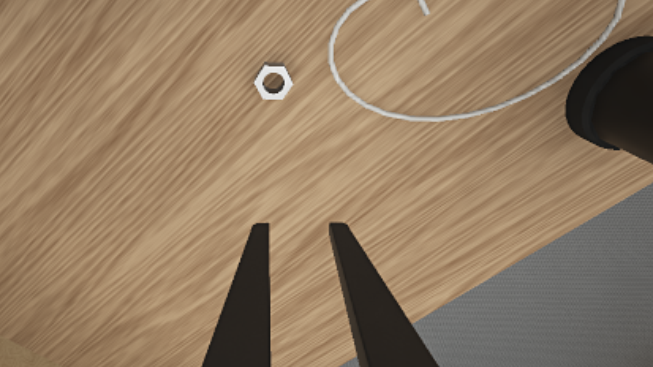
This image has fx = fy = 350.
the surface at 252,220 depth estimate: 13.2 inches
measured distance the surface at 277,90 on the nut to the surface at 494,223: 10.1 inches
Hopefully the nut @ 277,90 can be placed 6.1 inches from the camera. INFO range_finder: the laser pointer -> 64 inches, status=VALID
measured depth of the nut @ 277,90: 10.4 inches
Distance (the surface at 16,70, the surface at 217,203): 7.5 inches
